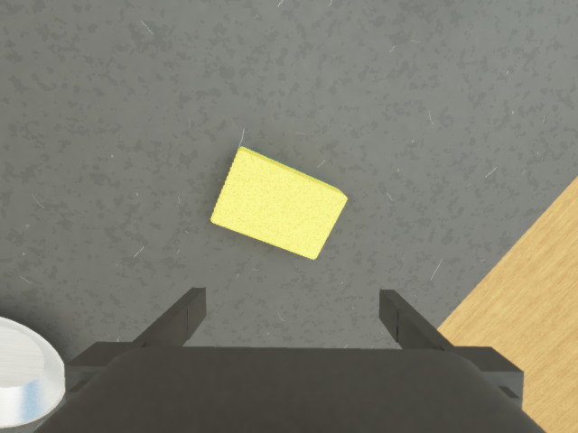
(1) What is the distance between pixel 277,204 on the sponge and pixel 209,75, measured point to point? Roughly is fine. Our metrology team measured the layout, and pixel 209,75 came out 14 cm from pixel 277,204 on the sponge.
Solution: 14 cm
